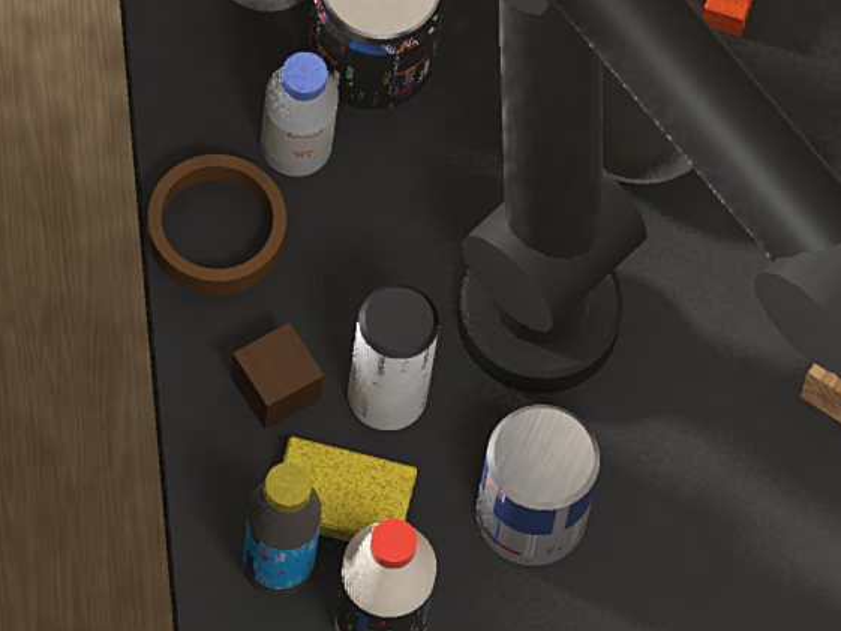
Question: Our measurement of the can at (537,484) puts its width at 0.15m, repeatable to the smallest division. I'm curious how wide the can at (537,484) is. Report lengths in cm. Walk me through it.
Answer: Actual span ≈ 15.0 cm (as stated)
So the width is 15.0 cm.
